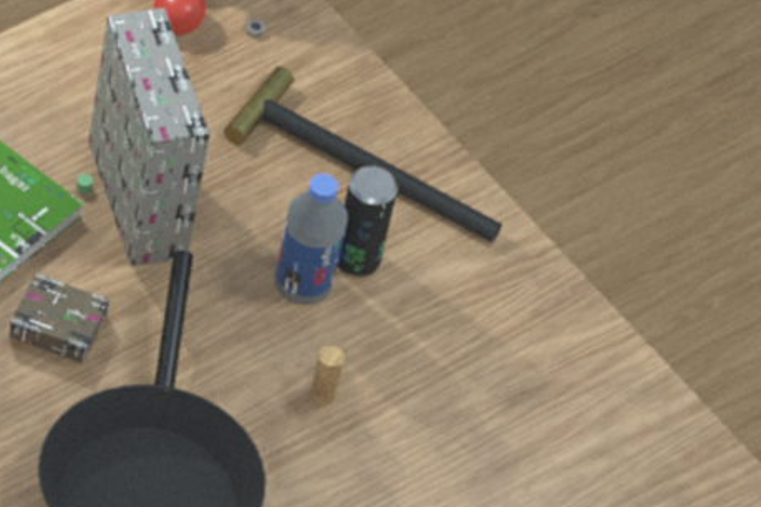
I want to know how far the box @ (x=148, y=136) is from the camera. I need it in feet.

16.9 feet.

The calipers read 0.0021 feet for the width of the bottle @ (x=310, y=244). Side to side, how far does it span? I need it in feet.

It looks closer to 0.2 feet, so I'd double-check that 0.0021 feet.

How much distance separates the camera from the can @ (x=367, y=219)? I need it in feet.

17.3 feet.

